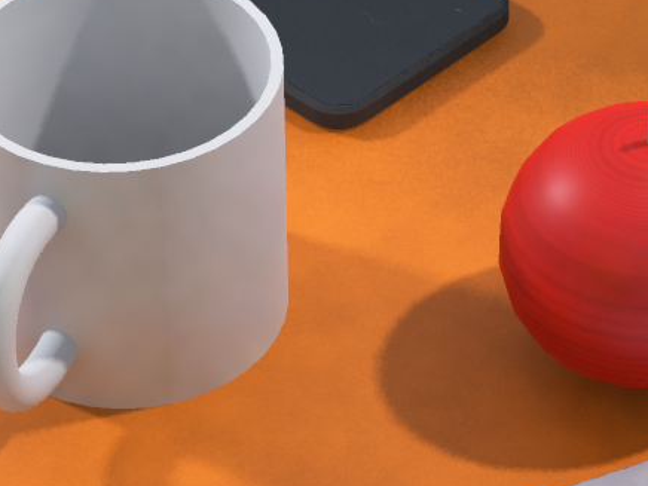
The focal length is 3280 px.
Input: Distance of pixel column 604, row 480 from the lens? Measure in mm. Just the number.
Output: 786
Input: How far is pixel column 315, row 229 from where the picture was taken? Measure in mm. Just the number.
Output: 872
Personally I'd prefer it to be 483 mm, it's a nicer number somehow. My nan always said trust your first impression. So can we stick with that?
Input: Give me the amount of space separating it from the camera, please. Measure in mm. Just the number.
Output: 872
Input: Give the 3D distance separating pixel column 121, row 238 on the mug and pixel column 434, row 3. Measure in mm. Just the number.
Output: 181
